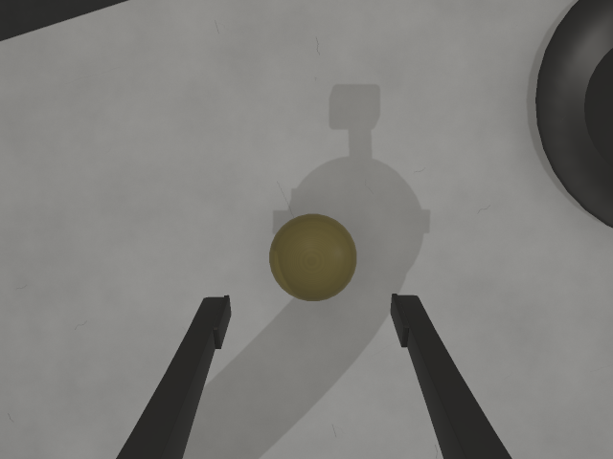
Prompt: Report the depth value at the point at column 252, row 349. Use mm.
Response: Roughly 328 millimetres.

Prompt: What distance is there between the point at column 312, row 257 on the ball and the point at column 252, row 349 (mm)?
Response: Roughly 120 millimetres.

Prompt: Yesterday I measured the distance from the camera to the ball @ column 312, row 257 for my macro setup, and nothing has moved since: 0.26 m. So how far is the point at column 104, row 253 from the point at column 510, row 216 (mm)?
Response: Roughly 348 millimetres.

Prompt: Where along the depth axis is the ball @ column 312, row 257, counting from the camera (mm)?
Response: 260 millimetres.

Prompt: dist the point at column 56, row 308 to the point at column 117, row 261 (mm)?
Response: Roughly 68 millimetres.

